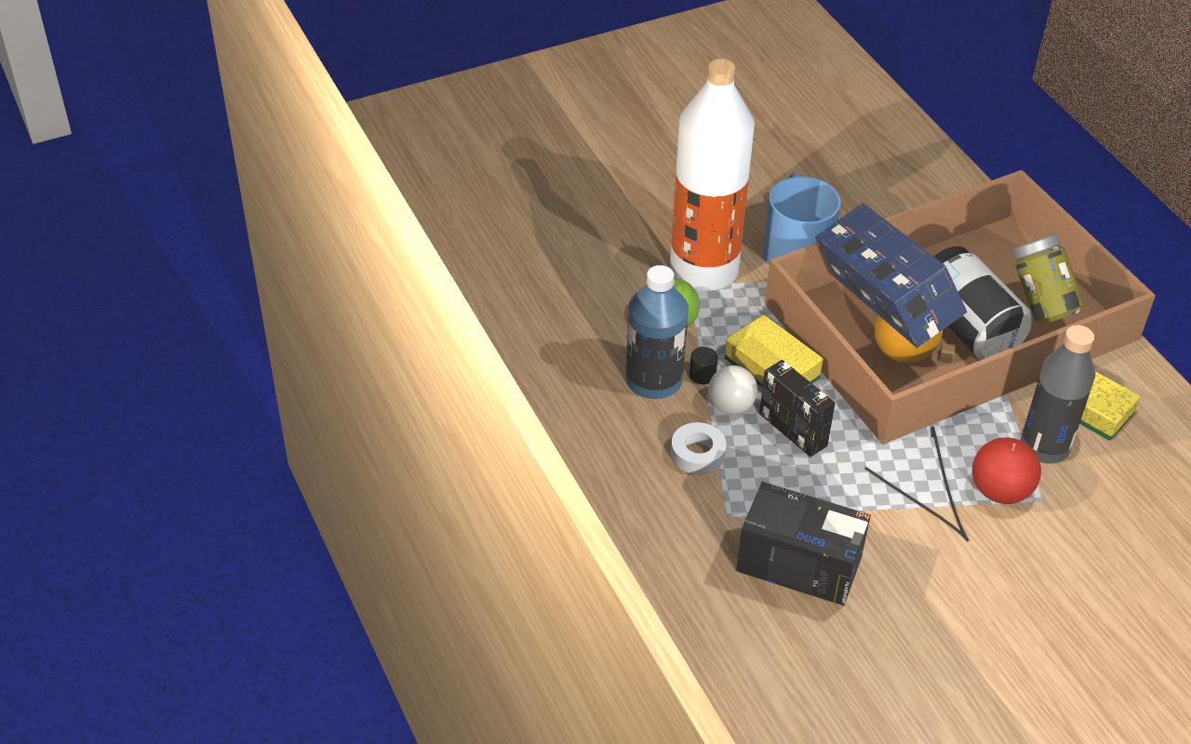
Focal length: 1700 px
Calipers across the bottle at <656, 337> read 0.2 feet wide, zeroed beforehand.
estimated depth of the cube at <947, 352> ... 6.1 feet
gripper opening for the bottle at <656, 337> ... 0.2 feet
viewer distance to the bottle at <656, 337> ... 5.8 feet
